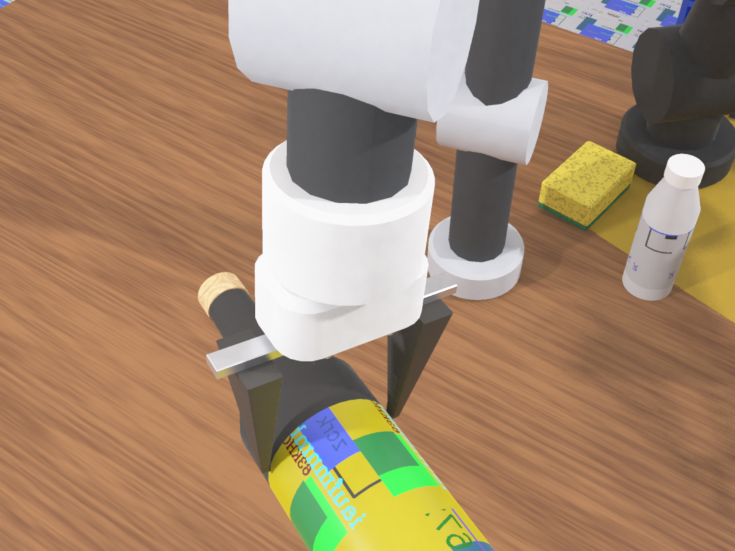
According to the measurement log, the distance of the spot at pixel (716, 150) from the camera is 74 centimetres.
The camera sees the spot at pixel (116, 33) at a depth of 91.5 centimetres.
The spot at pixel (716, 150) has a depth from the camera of 74 centimetres.
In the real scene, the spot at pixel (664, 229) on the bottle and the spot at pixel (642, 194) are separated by 13.9 centimetres, point to point.
